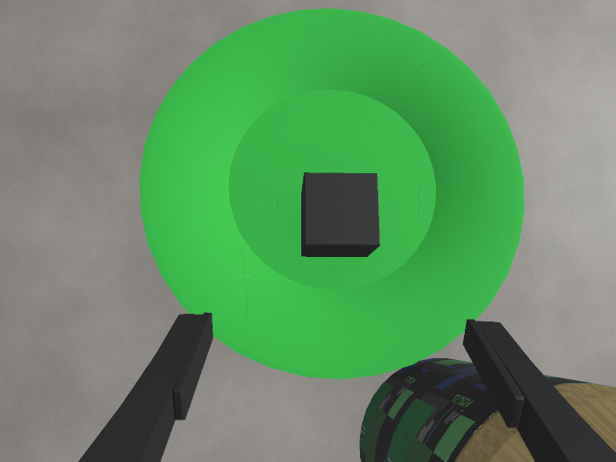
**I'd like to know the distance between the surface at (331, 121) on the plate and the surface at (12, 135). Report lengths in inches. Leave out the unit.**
6.1

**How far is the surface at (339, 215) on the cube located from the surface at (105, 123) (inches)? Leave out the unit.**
5

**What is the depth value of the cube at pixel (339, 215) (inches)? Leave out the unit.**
7.4

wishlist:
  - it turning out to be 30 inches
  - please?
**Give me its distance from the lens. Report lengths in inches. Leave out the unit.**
7.4

